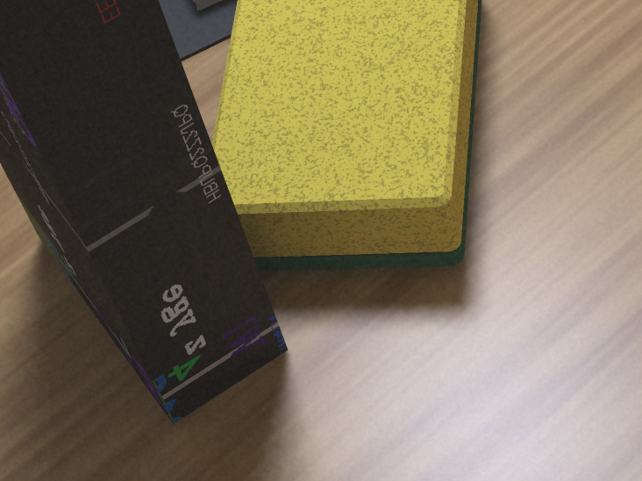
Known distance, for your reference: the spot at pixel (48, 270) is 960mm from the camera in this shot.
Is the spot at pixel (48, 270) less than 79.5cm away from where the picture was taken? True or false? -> false
